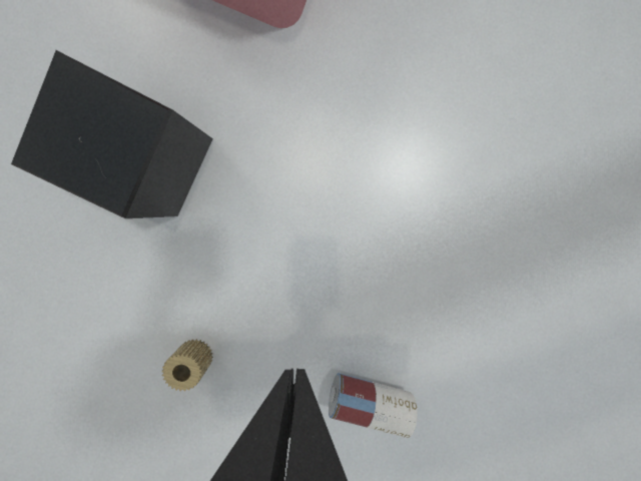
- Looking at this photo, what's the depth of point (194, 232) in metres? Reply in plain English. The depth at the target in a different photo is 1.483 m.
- Roughly 0.179 m.
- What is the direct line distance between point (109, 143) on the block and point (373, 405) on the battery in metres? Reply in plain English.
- That's roughly 0.192 m.
